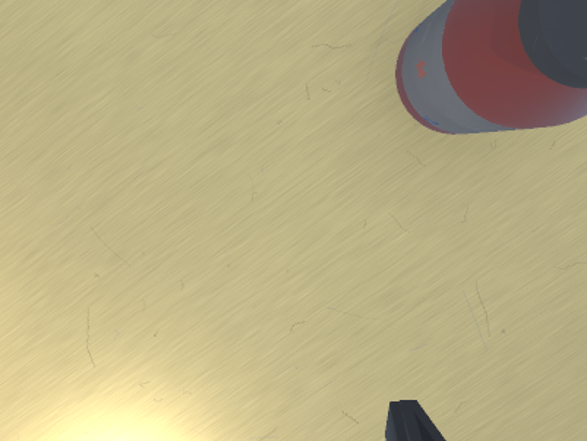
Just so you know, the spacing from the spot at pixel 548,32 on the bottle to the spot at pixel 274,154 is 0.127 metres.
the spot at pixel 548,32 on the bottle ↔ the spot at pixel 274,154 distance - 0.127 metres
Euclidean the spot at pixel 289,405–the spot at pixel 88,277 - 0.082 metres
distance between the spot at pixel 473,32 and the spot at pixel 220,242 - 0.119 metres
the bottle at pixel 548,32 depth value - 0.14 metres
